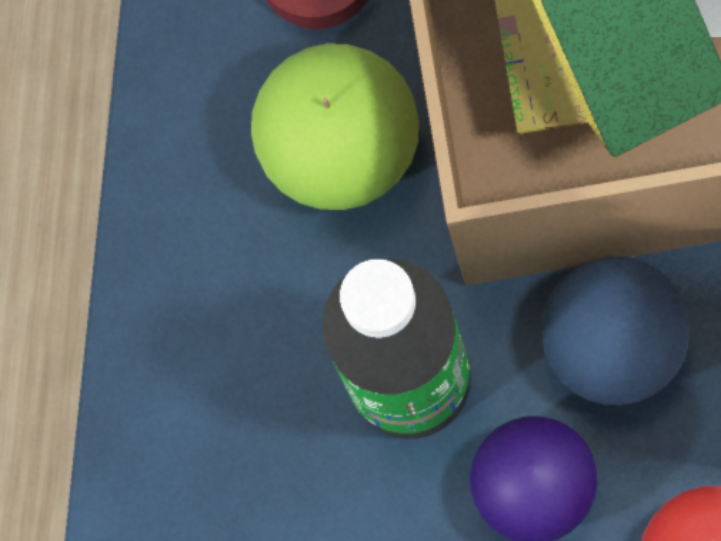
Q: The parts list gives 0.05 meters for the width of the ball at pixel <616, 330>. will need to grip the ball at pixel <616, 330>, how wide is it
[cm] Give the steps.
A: True size ≈ 5.0 cm (given)
No estimate is needed, so the answer is 5.0 cm.
